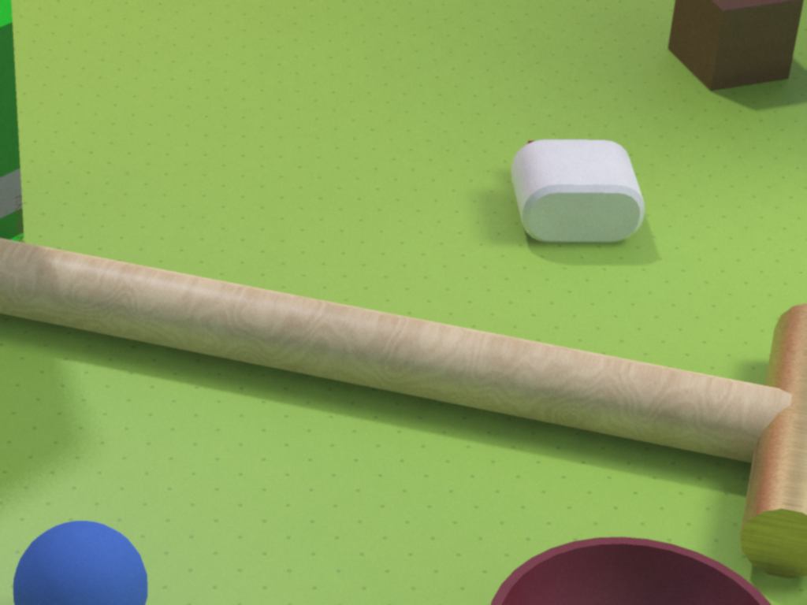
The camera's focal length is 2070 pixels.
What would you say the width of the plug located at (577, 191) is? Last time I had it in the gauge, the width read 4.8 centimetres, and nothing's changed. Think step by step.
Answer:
Real size ≈ 4.8 cm (as stated)
So the width is 4.8 cm.
